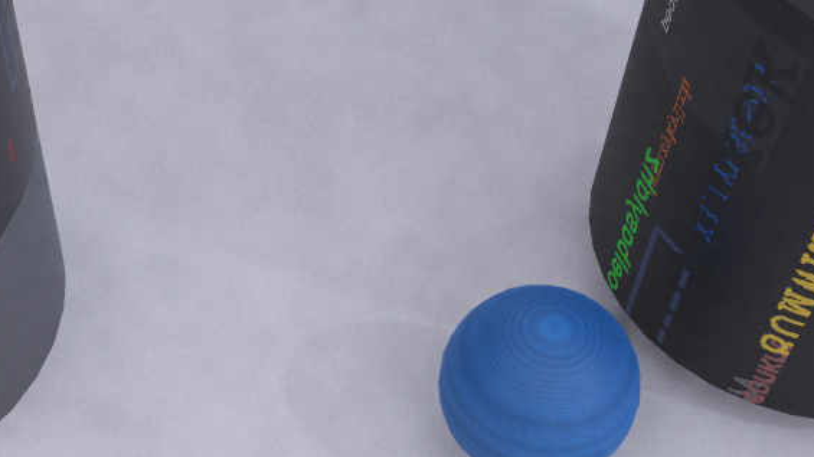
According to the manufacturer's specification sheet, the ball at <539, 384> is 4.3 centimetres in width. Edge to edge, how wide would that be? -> 4.3 centimetres
